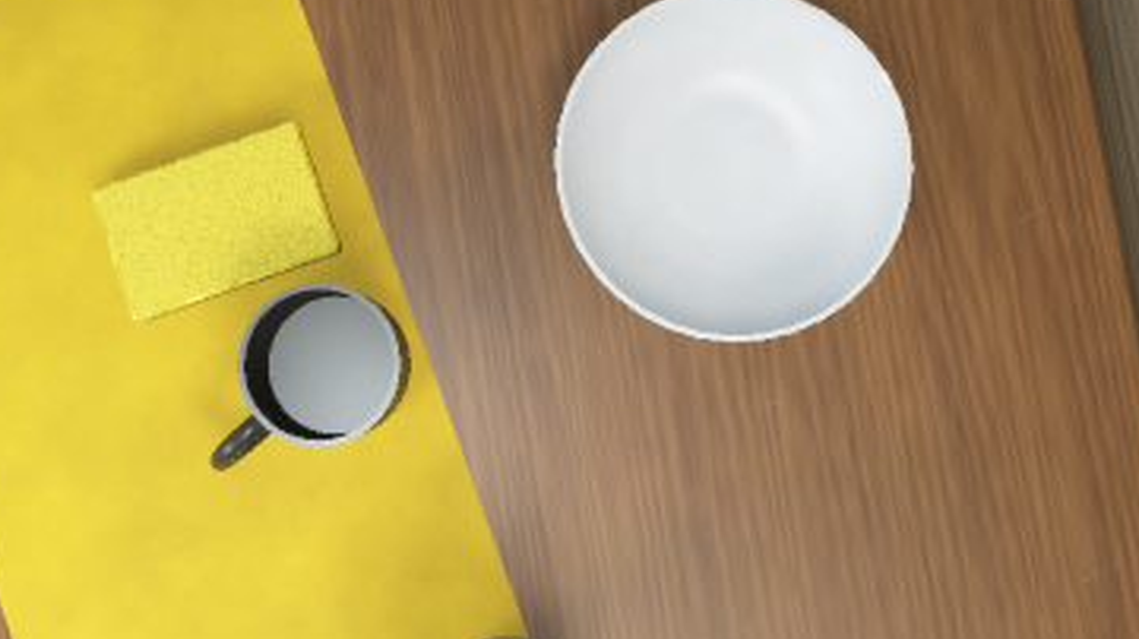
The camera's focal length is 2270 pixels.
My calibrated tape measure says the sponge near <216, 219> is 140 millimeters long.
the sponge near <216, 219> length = 140 millimeters
